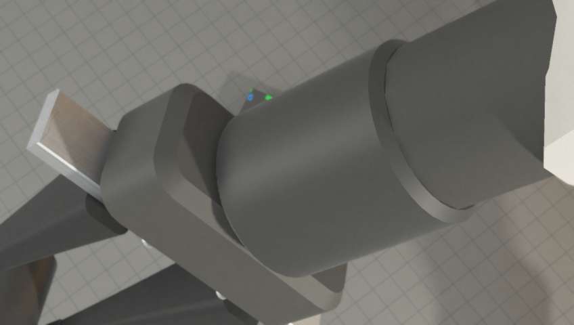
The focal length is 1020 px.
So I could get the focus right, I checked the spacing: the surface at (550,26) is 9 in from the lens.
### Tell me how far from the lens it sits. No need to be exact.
9 in

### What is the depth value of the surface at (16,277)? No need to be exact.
15 in

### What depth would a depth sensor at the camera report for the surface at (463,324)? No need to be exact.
29 in

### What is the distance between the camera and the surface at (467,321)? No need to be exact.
29 in

